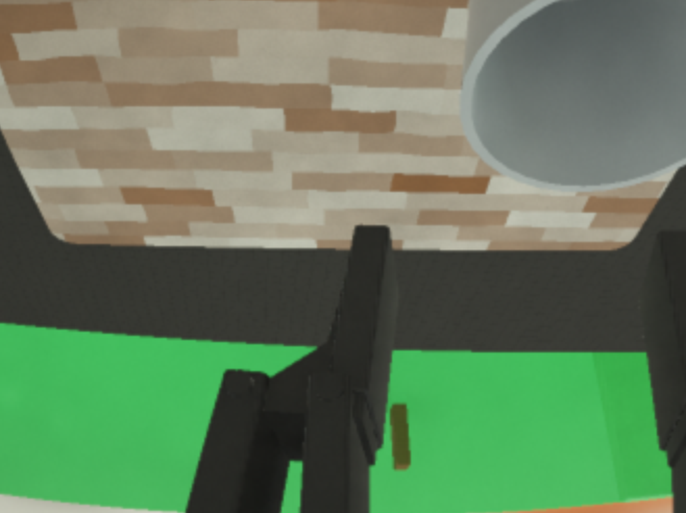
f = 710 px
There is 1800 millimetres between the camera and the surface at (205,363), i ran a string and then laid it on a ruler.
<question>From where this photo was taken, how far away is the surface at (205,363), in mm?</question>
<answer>1800</answer>
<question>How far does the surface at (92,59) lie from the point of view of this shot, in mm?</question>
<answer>215</answer>
